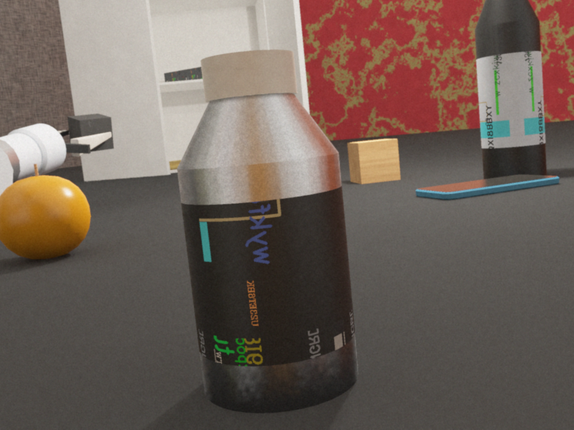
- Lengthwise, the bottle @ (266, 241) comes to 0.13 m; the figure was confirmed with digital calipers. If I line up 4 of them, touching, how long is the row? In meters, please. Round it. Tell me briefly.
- That would be 0.52 m.
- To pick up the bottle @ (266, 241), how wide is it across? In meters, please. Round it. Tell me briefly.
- The physical width of the bottle @ (266, 241) comes out to 0.06 m.
